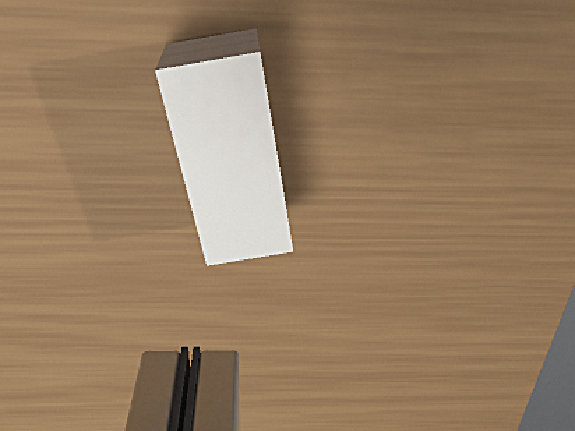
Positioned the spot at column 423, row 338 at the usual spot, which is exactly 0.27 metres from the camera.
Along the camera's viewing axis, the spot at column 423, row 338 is 0.27 metres out.
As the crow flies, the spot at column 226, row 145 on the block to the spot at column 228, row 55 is 0.03 metres.
